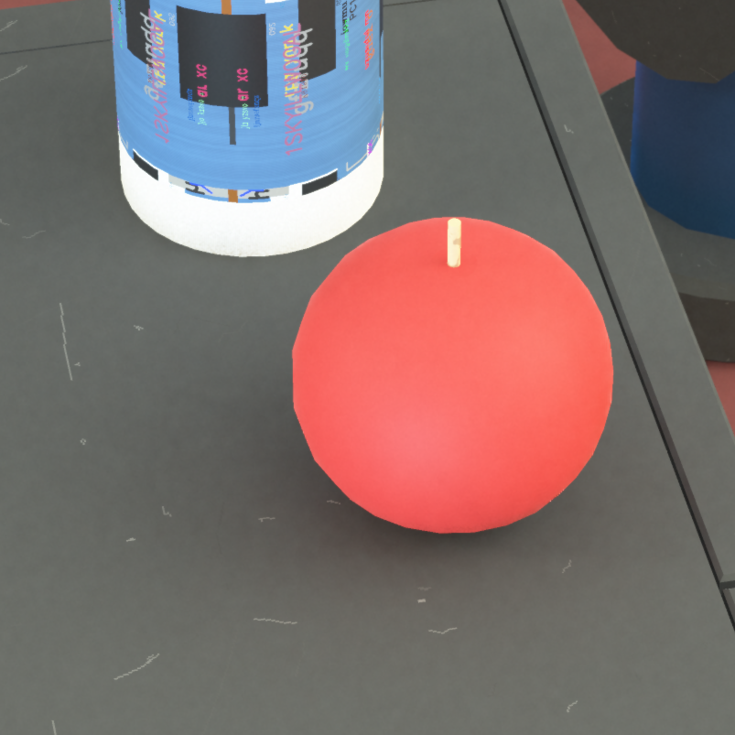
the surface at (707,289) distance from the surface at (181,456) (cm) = 51.1
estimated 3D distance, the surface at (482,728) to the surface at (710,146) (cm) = 56.1
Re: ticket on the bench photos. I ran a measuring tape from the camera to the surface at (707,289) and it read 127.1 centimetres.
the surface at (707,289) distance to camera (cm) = 127.1
